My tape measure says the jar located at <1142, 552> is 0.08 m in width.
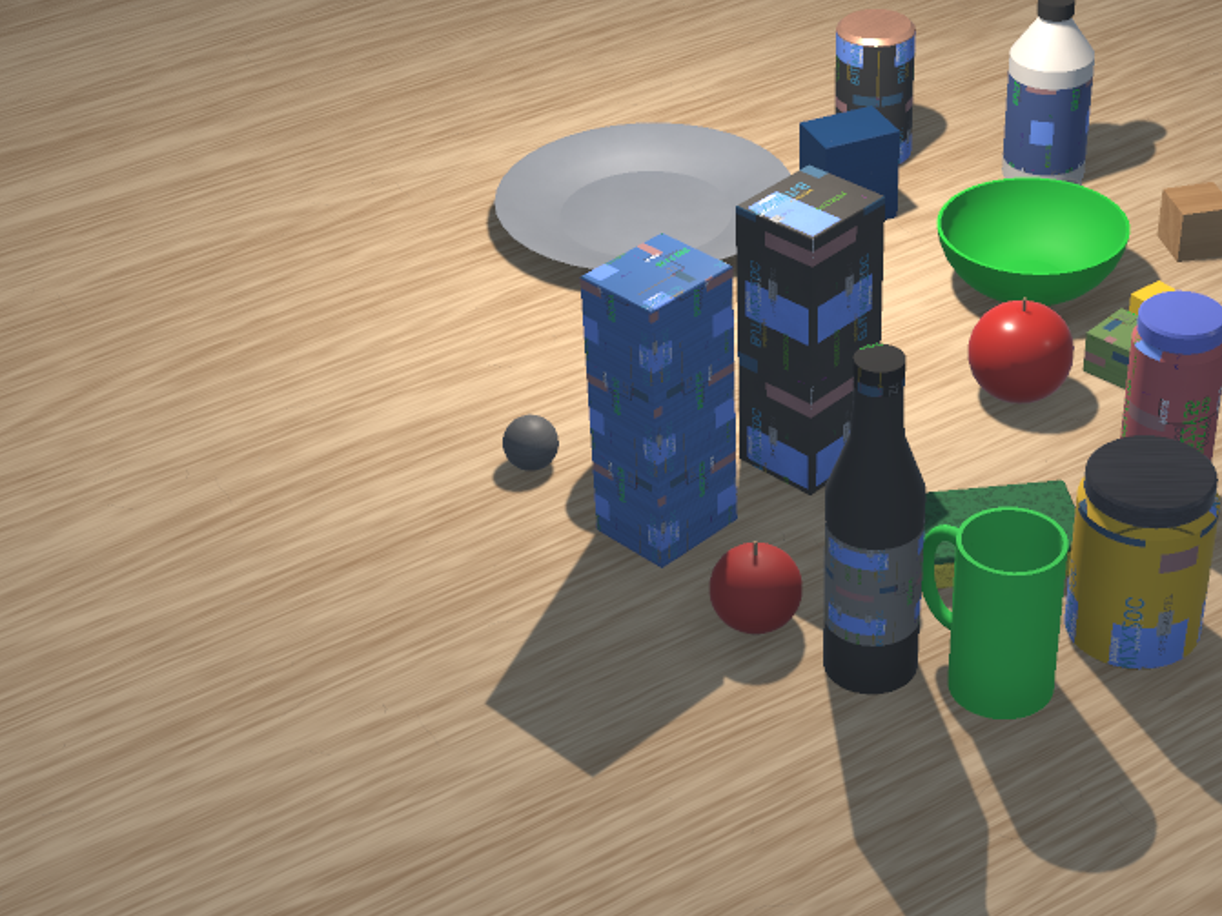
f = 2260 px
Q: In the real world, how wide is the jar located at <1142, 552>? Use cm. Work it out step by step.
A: True size ≈ 8.0 cm (your figure)
No estimate is needed, so the answer is 8.0 cm.
